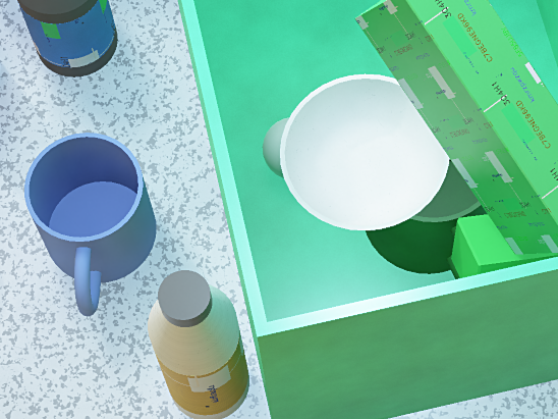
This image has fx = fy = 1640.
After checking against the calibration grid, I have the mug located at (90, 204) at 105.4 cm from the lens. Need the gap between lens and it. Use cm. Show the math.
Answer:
Depth = 105.4 cm (given)
So the depth is 105.4 cm.
